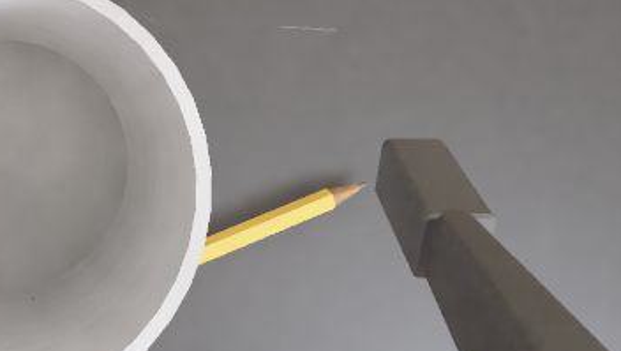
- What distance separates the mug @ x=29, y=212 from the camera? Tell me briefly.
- Somewhere near 219mm.
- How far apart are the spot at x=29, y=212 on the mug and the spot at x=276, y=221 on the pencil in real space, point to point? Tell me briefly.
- Just about 81mm.
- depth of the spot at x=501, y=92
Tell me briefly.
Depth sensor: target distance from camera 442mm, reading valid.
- It's 442mm away.
